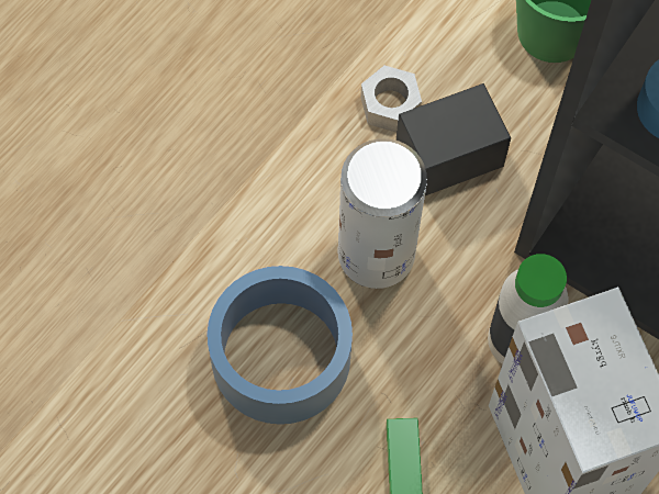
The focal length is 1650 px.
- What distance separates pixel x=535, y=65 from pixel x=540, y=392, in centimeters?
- My estimate is 33.2cm.
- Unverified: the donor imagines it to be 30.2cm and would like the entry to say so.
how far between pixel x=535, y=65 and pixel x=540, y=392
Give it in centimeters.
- About 33.2cm apart.
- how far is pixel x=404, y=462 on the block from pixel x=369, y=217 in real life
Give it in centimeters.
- roughly 16.8cm
